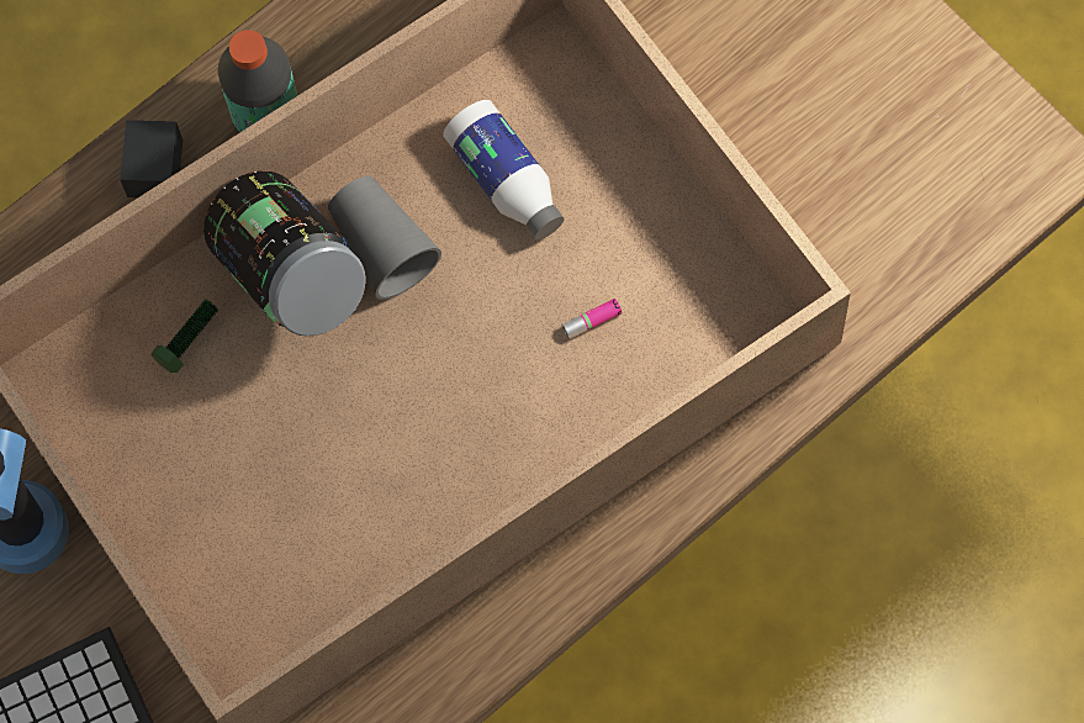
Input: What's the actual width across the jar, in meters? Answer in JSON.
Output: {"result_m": 0.09}
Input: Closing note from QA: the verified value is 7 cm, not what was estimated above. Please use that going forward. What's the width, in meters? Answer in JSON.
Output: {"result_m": 0.07}
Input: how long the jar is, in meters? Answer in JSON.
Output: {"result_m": 0.12}
